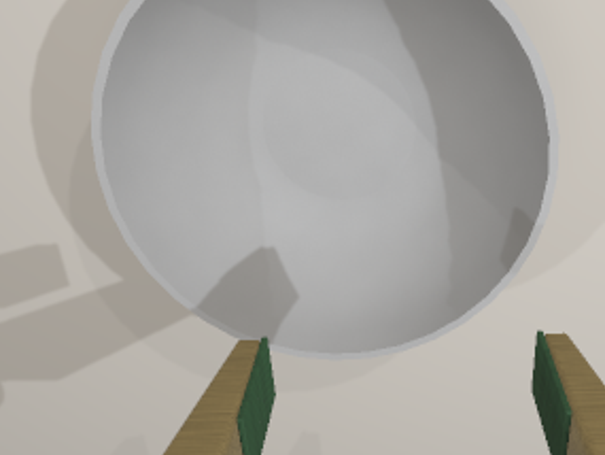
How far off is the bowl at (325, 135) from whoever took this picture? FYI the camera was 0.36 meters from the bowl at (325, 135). 0.36 meters, as you mentioned.
